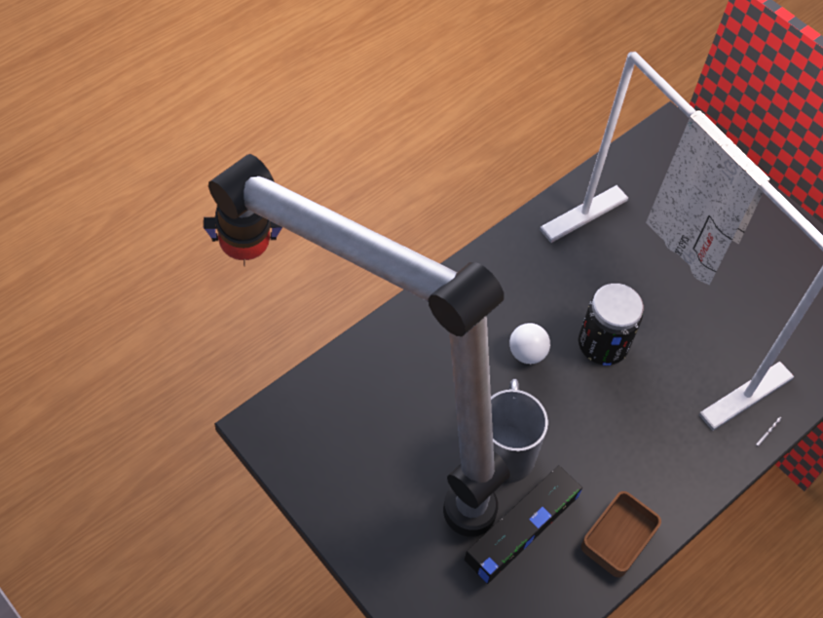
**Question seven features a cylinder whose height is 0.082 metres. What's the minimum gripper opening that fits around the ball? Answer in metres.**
About 0.06 metres.

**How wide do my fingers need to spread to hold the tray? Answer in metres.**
About 0.07 metres.

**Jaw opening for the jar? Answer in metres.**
About 0.07 metres.

